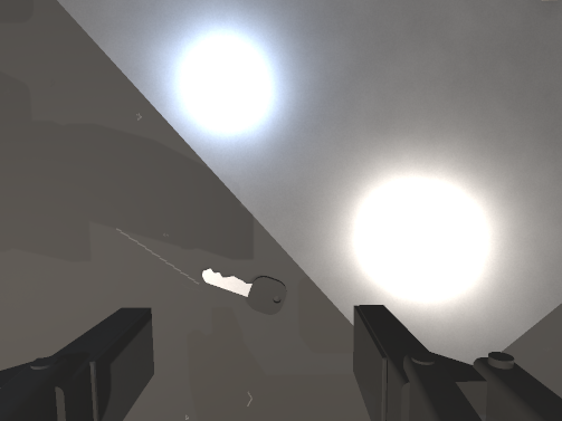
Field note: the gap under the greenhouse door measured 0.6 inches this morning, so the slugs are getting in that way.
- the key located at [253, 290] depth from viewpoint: 8.5 inches
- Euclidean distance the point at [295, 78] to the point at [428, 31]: 2.7 inches
